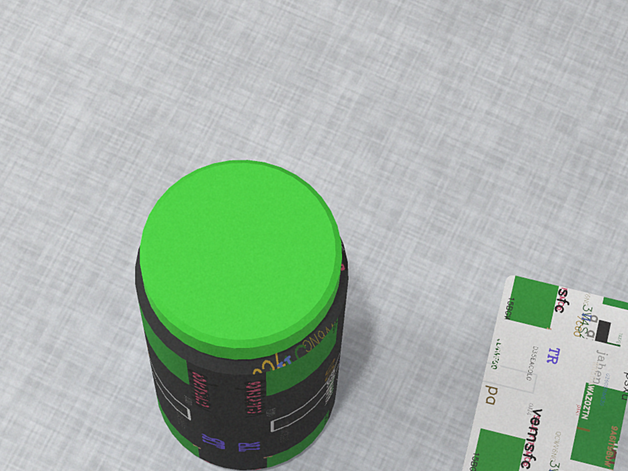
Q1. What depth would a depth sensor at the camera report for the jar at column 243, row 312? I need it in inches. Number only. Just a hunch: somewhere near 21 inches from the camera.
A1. 22.5

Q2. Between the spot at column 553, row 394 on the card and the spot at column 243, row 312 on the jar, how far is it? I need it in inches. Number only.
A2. 7.2

